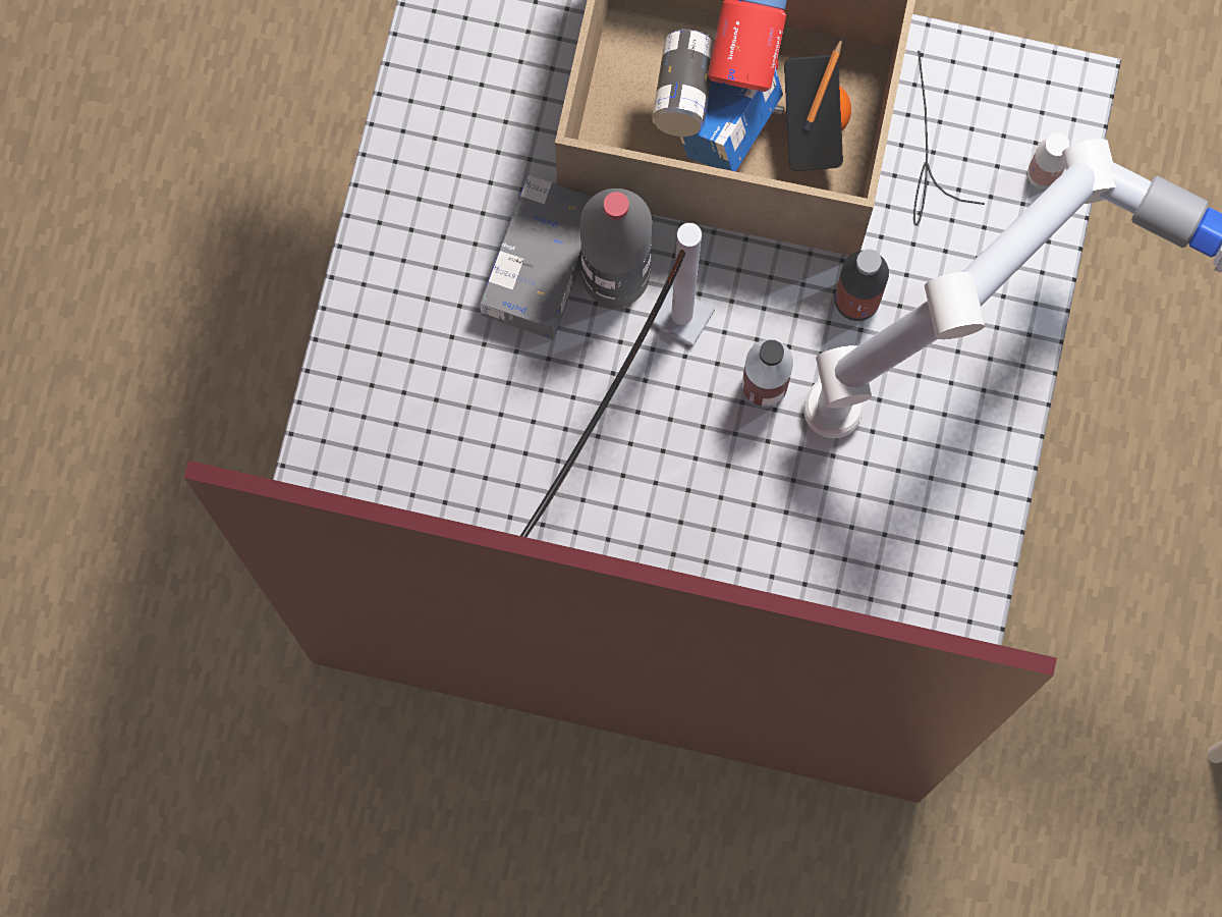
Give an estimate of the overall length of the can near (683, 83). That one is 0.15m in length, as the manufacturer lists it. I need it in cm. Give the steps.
Actual span: about 15.0 cm (as stated)
So the length is 15.0 cm.
